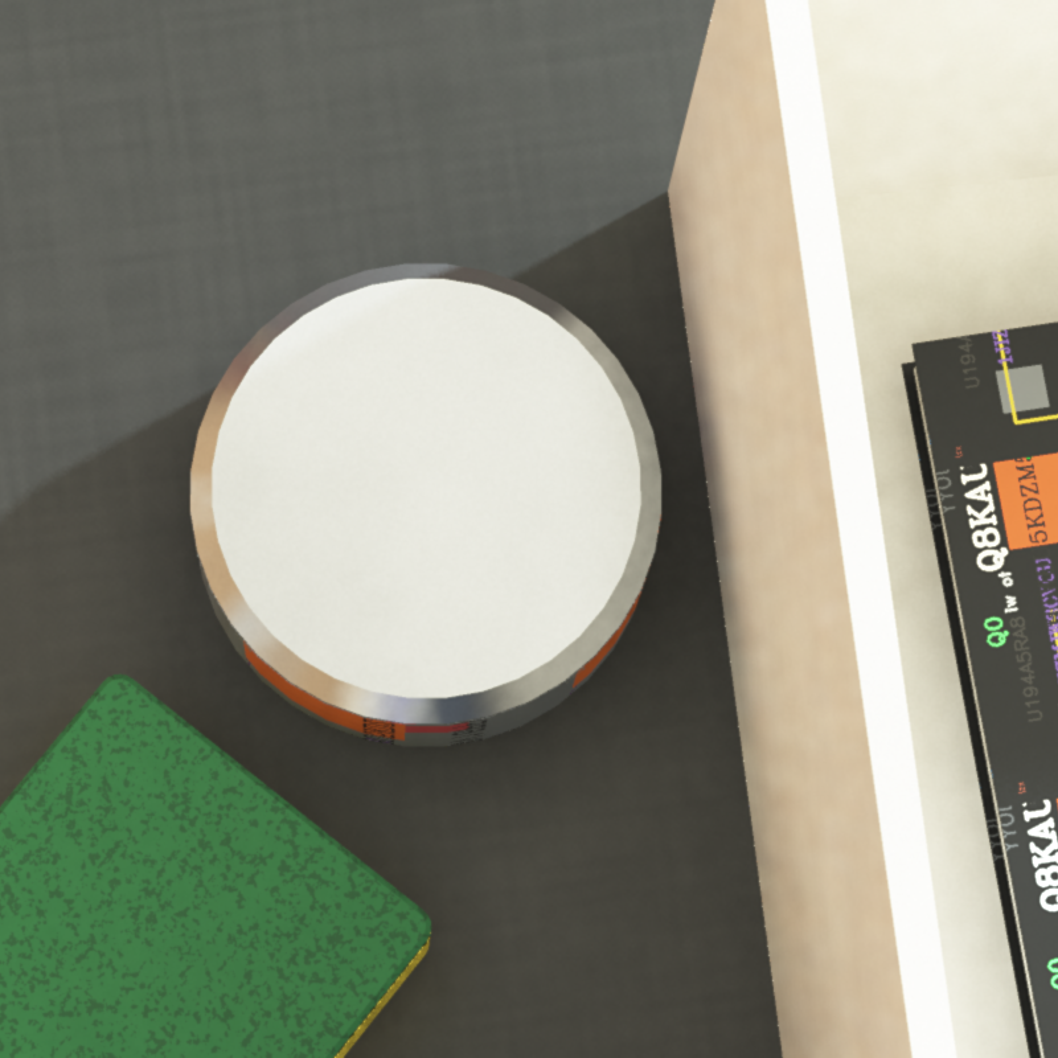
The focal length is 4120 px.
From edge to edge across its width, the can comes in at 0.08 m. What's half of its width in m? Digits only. 0.04
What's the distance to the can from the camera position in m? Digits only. 0.7
